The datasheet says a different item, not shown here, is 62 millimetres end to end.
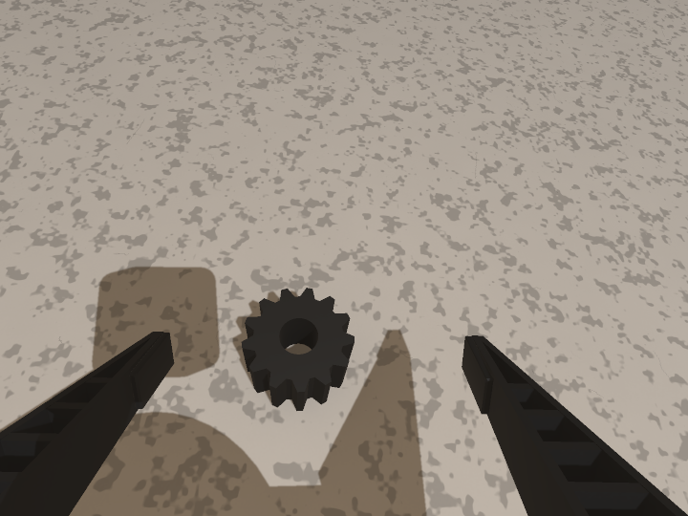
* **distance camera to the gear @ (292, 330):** 162 millimetres
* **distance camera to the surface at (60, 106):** 238 millimetres
